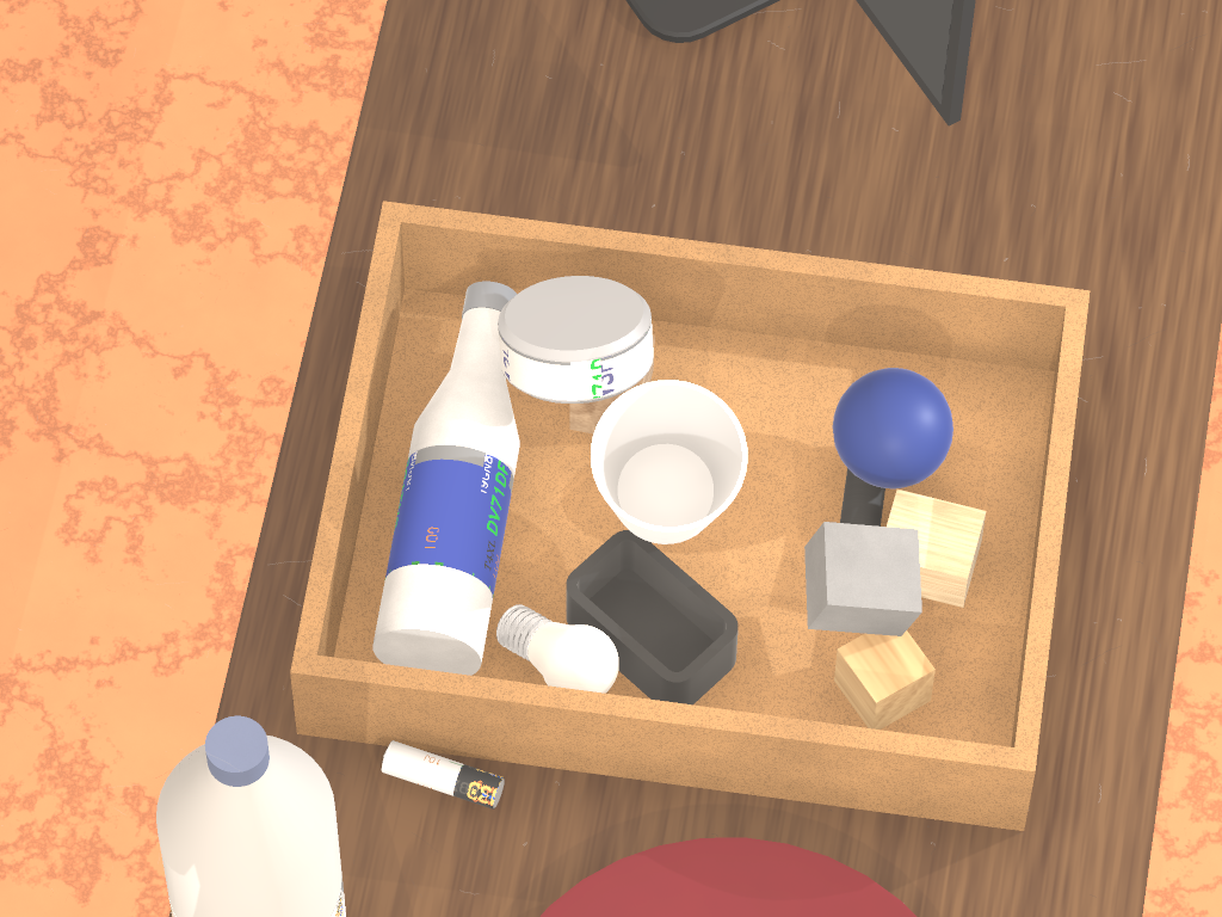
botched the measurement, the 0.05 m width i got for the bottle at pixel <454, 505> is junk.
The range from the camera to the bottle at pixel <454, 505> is 2.71 m.
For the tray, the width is 0.06 m.
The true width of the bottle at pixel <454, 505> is 0.06 m.
